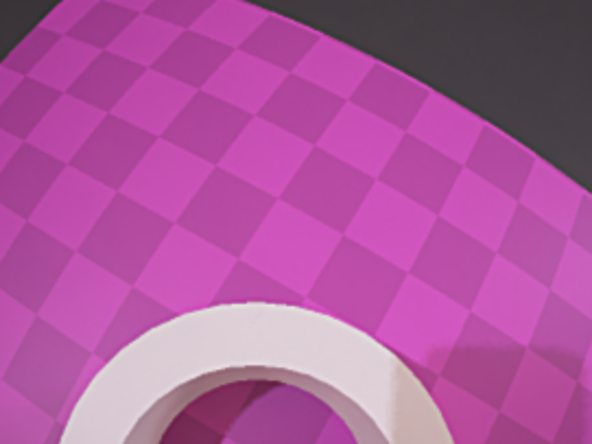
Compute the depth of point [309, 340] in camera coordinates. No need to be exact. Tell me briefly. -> Close to 12 cm.
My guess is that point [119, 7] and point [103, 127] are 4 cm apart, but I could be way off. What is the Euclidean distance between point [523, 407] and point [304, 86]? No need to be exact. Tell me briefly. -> Somewhere around 16 cm.
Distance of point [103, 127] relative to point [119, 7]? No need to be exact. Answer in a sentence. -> The distance is about 8 cm.
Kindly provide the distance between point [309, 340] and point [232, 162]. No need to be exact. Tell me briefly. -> Around 9 cm, point to point.
